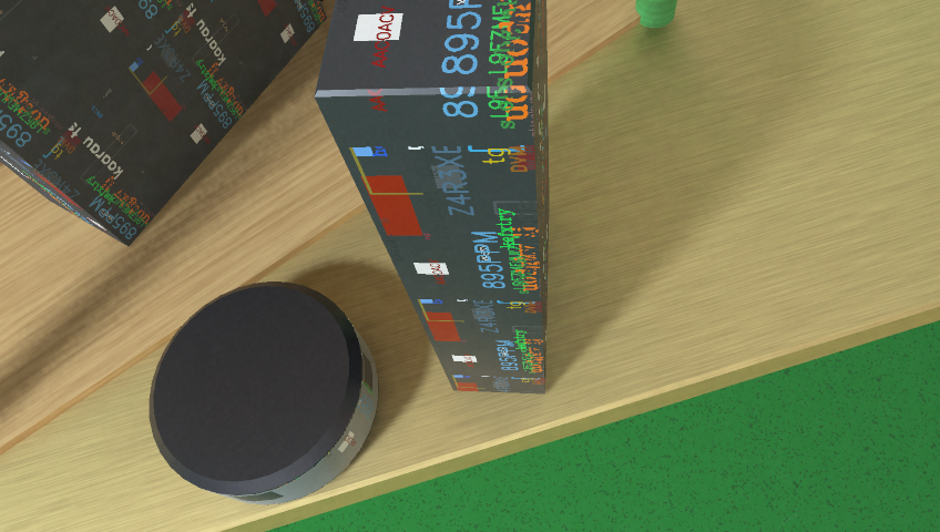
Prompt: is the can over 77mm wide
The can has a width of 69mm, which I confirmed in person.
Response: no

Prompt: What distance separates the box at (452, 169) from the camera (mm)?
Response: 113mm

